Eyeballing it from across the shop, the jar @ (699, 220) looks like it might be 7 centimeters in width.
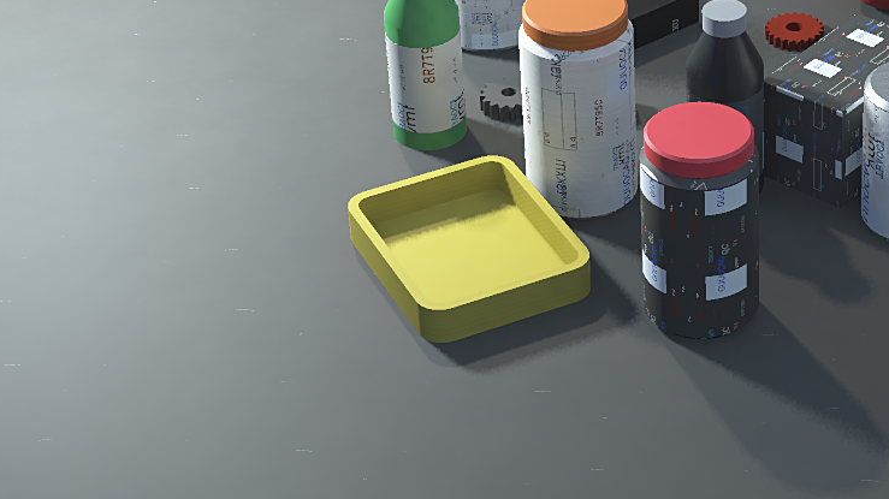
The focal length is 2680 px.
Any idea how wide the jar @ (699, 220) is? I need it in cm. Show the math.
Depth ~ 169.9 cm
Opposite edges: (641, 220), (758, 220)
Apparent span = 758 - 641 = 117 px
Physical span = depth * apparent span / focal length = 169.9 * 117 / 2680 = 7.4 cm
